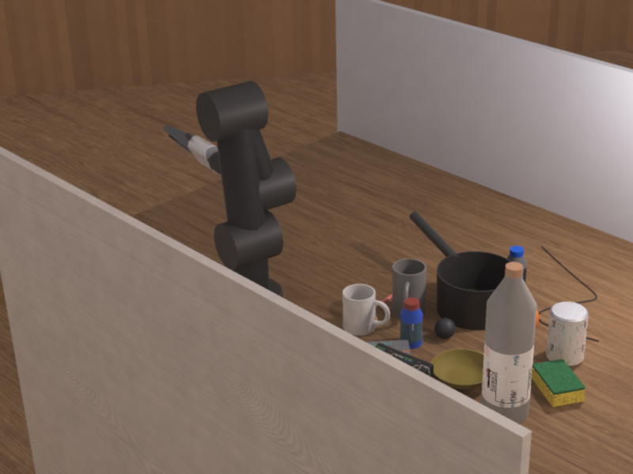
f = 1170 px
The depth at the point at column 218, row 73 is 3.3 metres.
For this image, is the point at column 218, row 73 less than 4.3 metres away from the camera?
Yes

